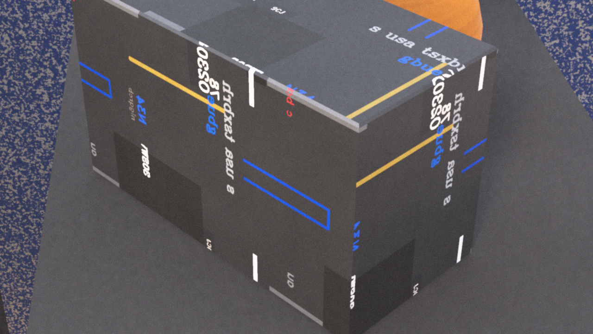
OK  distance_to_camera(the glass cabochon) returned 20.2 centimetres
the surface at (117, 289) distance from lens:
33.7 centimetres
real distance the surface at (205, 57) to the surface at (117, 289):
8.4 centimetres
